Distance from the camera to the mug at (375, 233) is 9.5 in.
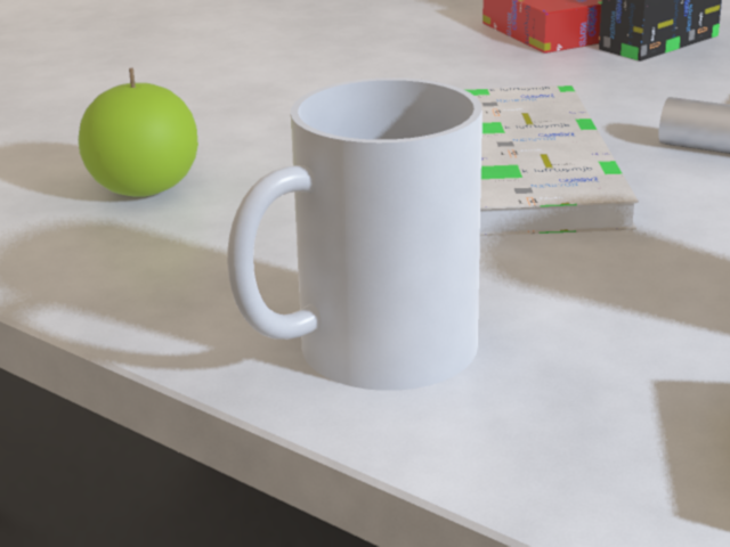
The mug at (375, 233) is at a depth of 9.5 in.
